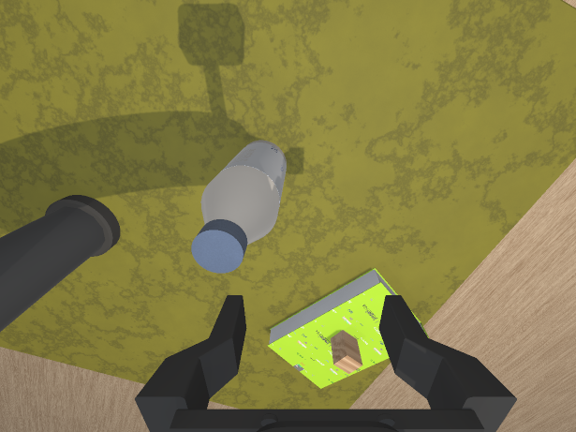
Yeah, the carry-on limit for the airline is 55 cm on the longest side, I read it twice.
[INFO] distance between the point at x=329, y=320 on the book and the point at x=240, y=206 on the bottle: 29.2 cm.
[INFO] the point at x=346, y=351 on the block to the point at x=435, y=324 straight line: 144.7 cm.
